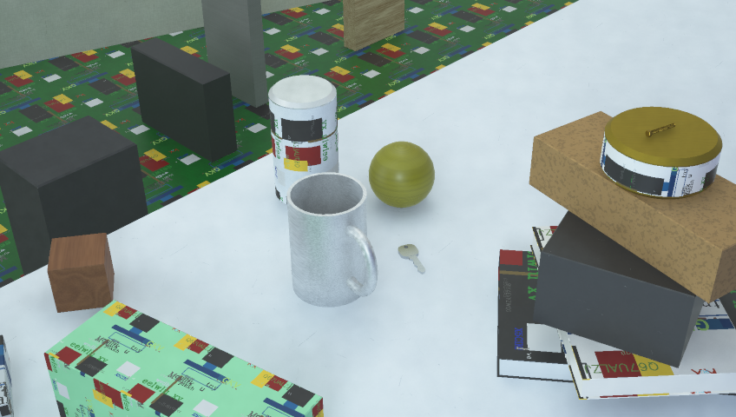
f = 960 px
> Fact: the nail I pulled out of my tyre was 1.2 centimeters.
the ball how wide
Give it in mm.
about 64 millimetres
